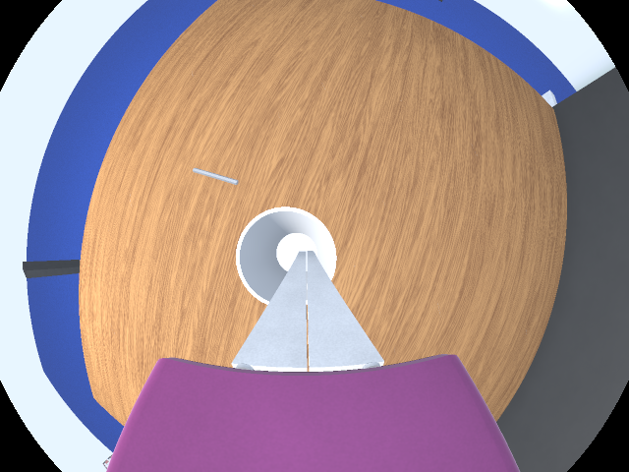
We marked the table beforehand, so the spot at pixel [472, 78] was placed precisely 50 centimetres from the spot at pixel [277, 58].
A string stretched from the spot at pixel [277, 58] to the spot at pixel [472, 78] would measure 50 centimetres.
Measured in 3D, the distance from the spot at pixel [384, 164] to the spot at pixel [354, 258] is 16.8 centimetres.
